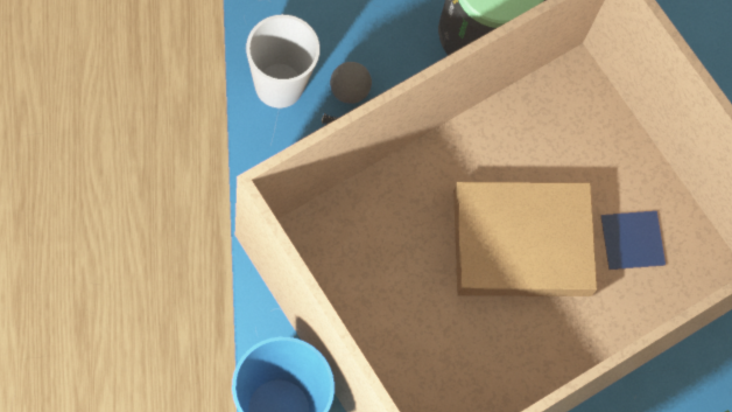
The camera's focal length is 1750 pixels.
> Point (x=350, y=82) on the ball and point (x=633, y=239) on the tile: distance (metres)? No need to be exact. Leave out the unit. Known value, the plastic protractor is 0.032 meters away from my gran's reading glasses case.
0.3
